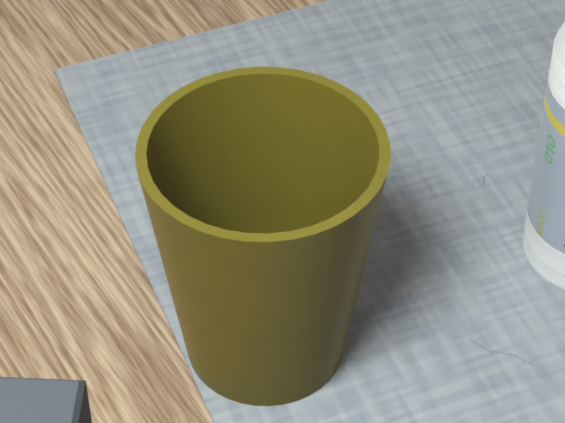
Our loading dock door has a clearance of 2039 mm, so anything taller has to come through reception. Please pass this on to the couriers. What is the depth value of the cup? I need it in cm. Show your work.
Actual size ≈ 6.2 cm
Endpoints: (147, 206), (366, 259)
Apparent size = √((366 − 147)² + (259 − 206)²) = 225 px
Focal length ≈ 1570 px
Depth = focal length × actual size / apparent size = 1570 × 6.2 / 225 = 43.3 cm
